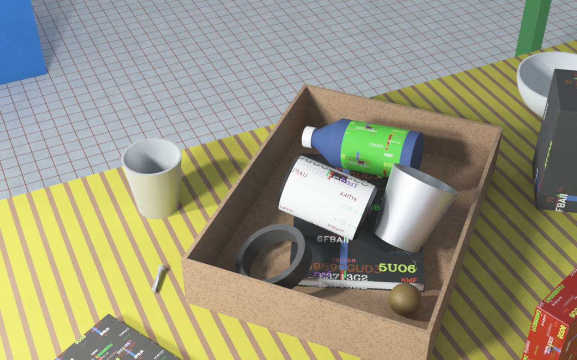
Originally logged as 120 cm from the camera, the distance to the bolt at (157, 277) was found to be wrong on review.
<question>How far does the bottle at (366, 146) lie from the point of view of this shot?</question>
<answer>113.5 cm</answer>
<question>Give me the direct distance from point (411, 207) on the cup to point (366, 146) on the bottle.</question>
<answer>15.5 cm</answer>
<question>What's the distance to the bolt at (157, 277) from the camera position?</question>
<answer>105.1 cm</answer>
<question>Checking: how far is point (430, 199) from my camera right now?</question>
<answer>100.3 cm</answer>
